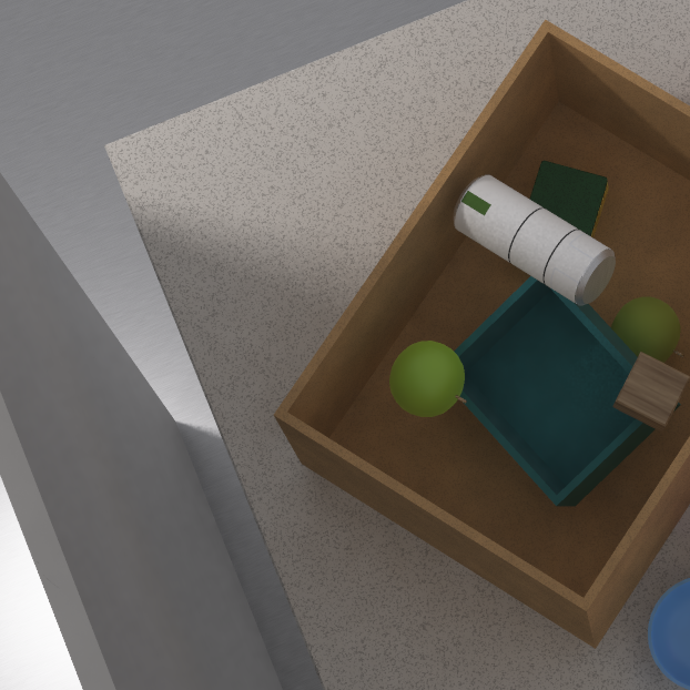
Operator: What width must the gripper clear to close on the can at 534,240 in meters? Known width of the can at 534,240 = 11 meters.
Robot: 11 meters can't be right. It looks like about 0.05 meters.
